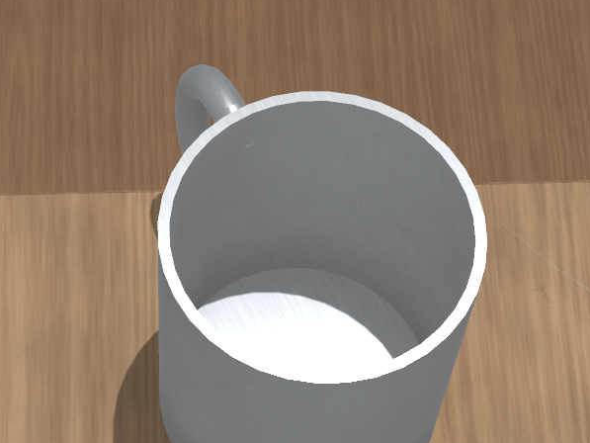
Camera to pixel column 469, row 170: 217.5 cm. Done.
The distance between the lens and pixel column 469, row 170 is 217.5 cm.
